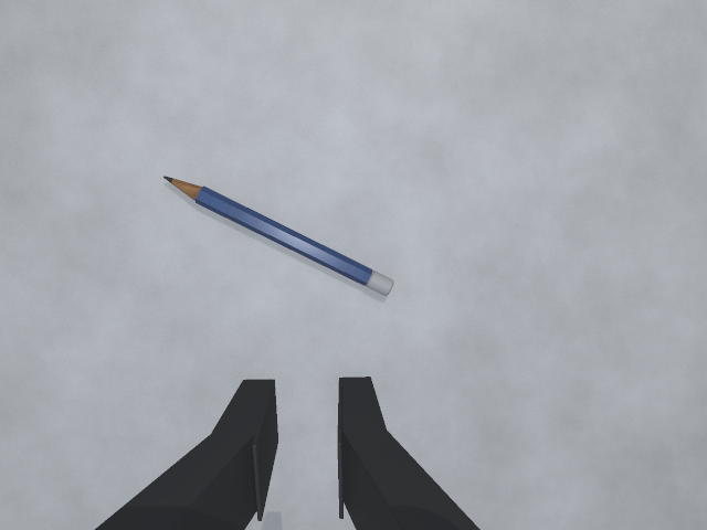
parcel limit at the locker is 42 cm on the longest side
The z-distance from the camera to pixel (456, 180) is 29.2 cm.
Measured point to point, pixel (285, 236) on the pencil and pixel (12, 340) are 16.3 cm apart.
